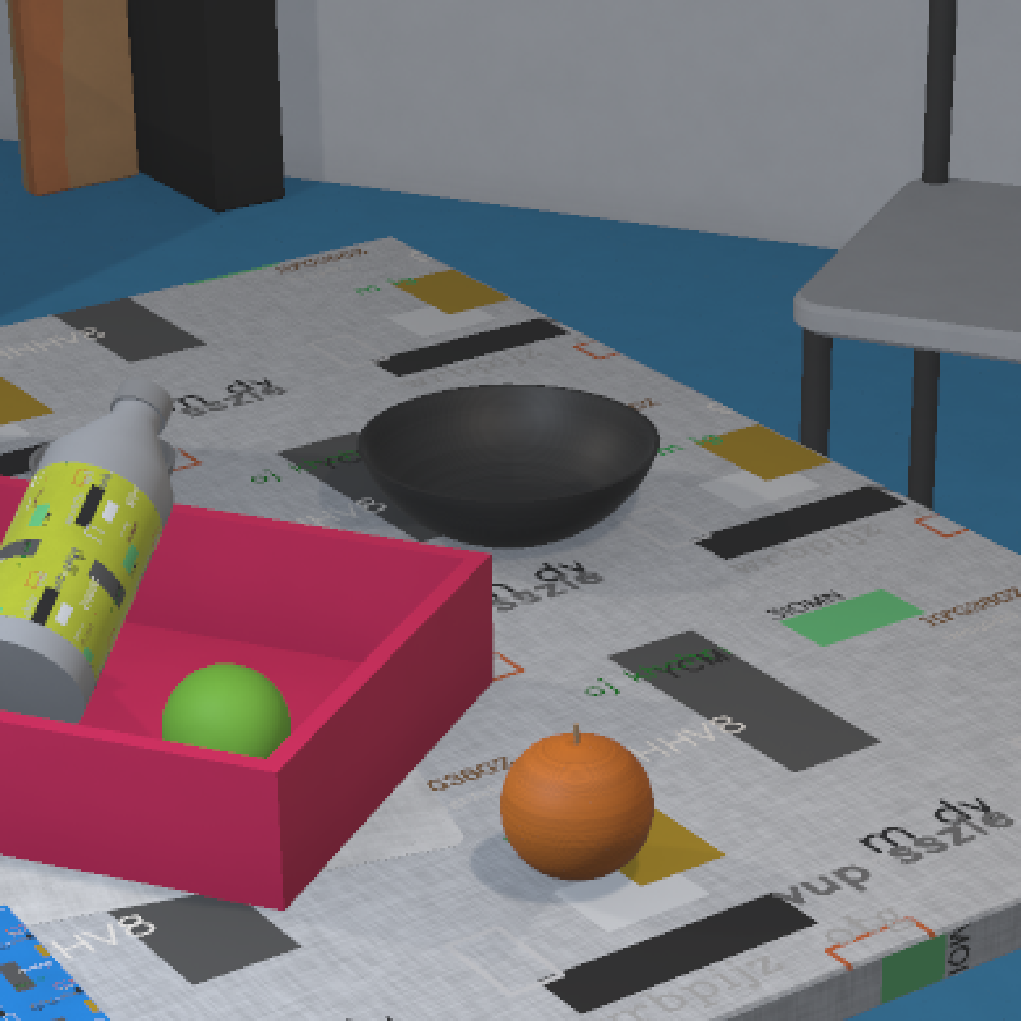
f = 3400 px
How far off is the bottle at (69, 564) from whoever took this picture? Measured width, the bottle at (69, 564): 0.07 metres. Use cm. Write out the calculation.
Real span ≈ 7.0 cm (your figure)
Edge pixels: (12, 521), (141, 578)
Span in pixels = √((141 - 12)² + (578 - 521)²) = 141 px
Depth = focal length · real span / span in pixels = 3400 · 7.0 / 141 = 168.8 cm
